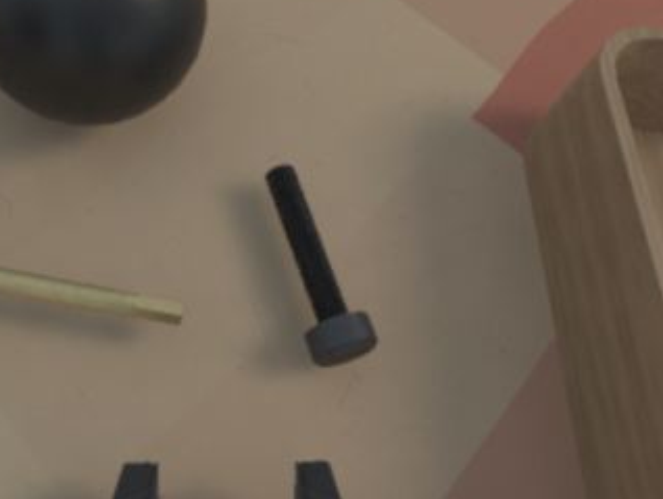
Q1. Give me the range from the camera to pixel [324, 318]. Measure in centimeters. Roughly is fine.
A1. 17

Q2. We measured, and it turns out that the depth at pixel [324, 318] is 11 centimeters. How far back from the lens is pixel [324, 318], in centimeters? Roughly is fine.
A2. 11

